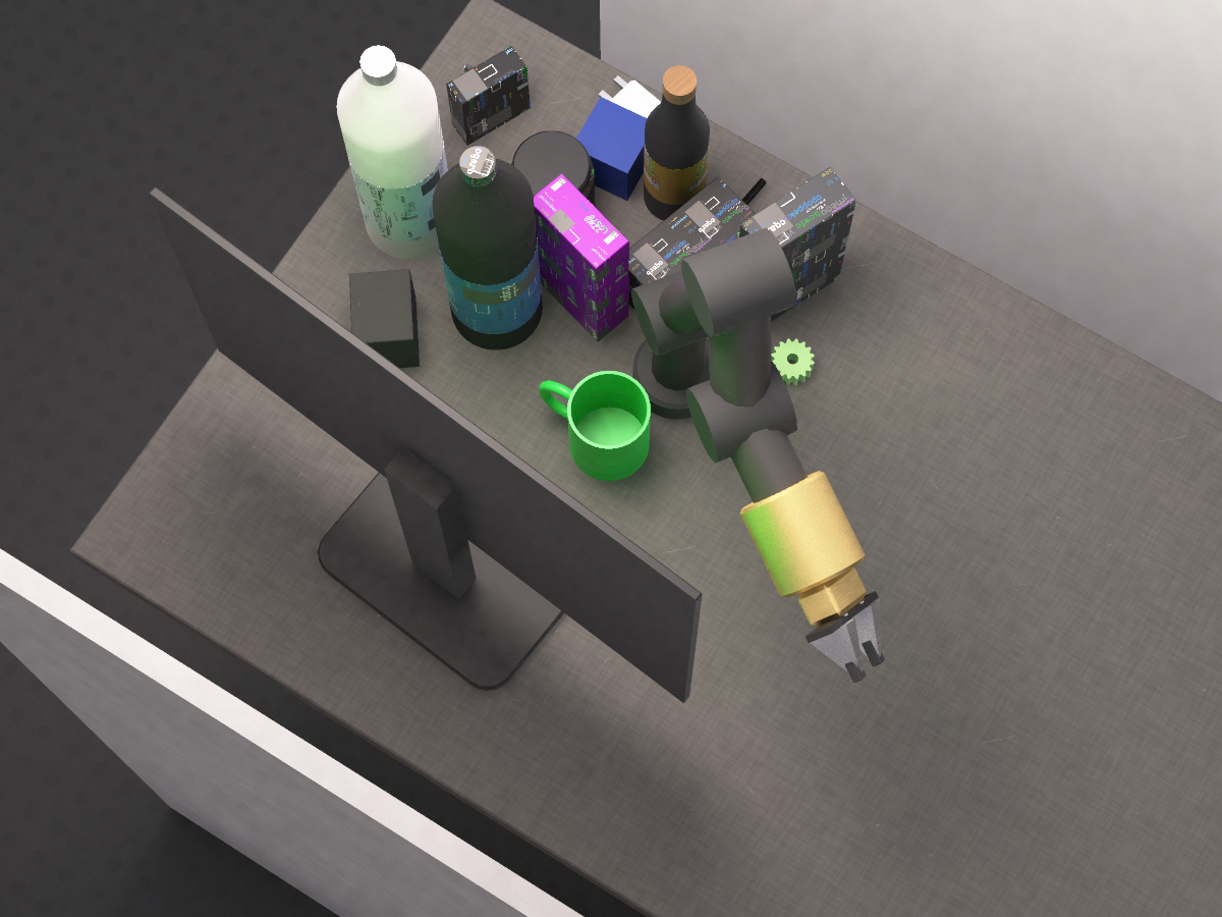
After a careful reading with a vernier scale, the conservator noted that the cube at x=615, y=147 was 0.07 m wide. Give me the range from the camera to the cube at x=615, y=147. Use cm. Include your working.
Real size ≈ 7.0 cm, as given
Edge pixels: (581, 131), (642, 162)
Apparent size = √((642 − 581)² + (162 − 131)²) = 68 px
Focal length ≈ 2280 px
Distance from the camera = focal length × real size ÷ apparent size = 2280 × 7.0 ÷ 68 = 234.7 cm
